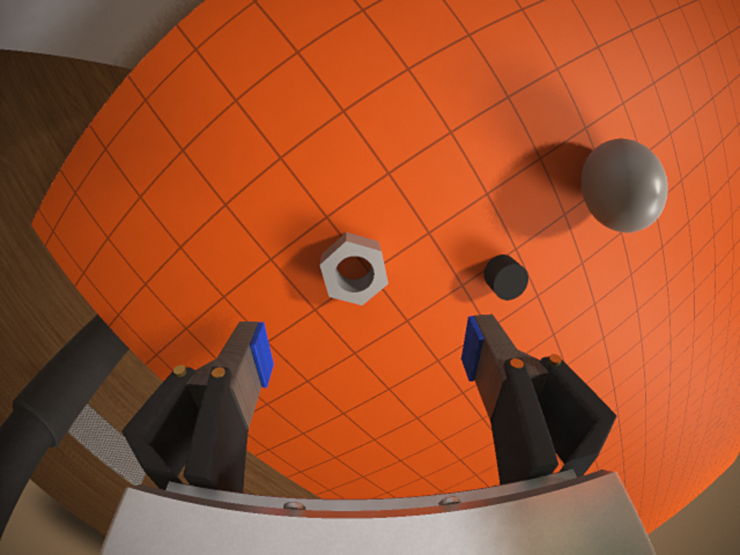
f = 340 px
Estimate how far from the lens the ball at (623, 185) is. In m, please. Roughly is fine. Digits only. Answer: 0.16
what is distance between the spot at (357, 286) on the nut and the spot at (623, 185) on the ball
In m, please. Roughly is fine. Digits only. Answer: 0.18
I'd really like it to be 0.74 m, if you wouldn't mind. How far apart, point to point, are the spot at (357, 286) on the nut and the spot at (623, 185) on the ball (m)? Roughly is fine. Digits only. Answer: 0.18
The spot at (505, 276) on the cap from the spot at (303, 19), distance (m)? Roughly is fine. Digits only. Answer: 0.21
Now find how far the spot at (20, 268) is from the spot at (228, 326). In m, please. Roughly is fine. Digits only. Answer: 1.79
